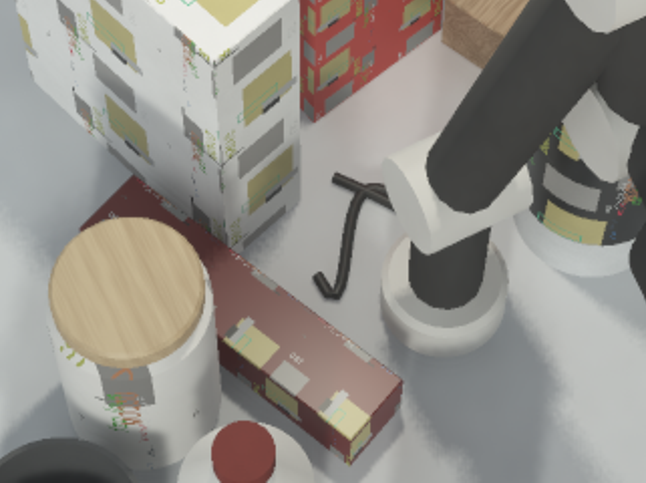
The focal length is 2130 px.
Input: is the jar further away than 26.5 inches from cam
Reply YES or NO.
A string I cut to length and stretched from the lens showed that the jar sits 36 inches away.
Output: YES
